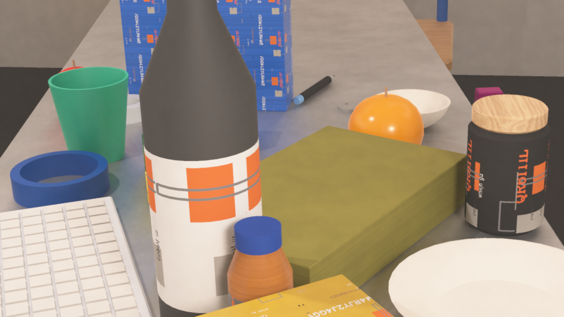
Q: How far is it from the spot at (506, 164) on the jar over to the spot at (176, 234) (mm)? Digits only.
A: 305
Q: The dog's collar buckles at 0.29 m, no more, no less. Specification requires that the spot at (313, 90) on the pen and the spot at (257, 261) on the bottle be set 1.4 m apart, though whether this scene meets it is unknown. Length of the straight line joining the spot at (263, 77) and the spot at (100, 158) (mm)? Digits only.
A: 257
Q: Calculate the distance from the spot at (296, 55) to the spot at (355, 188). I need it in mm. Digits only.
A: 597
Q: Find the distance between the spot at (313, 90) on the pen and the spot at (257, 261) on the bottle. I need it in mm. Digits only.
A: 615
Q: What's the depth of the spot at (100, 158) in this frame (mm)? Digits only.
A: 941
